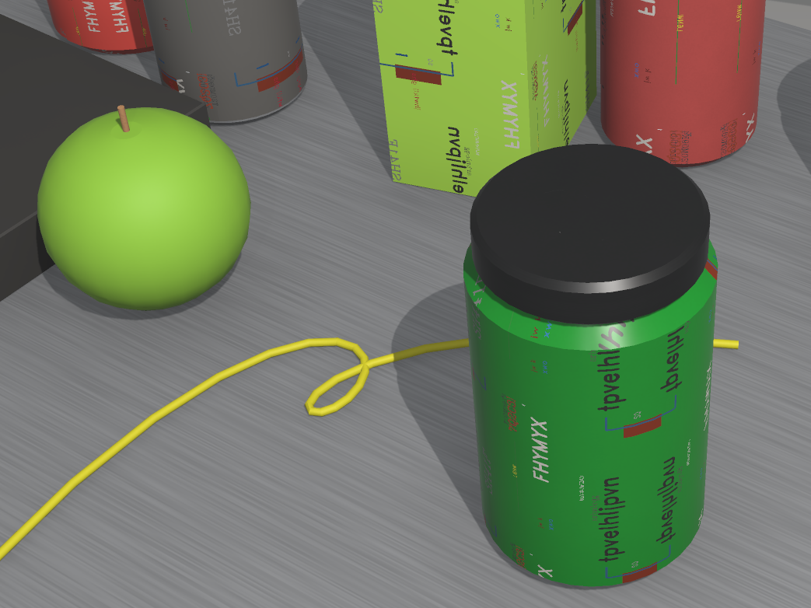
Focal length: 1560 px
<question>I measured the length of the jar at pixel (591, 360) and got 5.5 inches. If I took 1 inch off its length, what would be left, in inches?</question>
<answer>4.5 inches</answer>
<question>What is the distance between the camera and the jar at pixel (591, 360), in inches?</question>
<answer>17 inches</answer>
